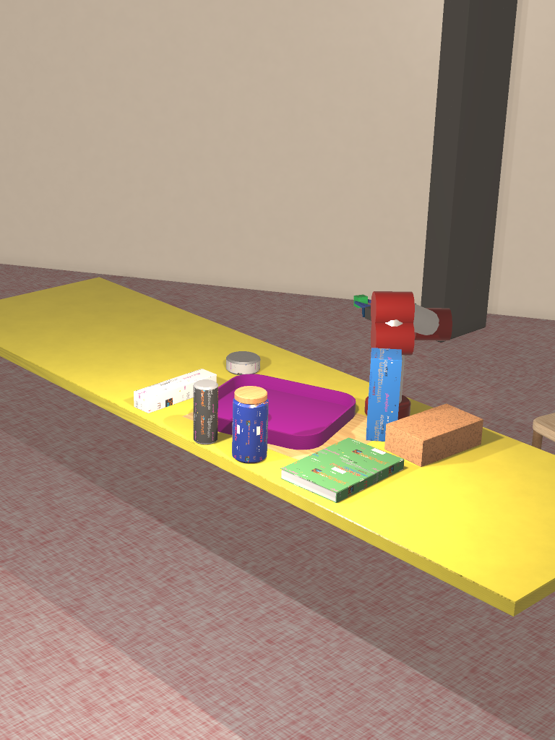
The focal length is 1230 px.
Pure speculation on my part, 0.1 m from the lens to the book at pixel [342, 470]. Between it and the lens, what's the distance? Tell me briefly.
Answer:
Its depth is about 2.5 m.
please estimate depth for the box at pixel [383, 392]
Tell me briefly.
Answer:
That's 2.65 m.
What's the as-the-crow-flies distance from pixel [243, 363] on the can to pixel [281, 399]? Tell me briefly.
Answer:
About 0.18 m, straight-line.
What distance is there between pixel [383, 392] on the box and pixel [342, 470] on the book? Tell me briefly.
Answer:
0.24 m or so.
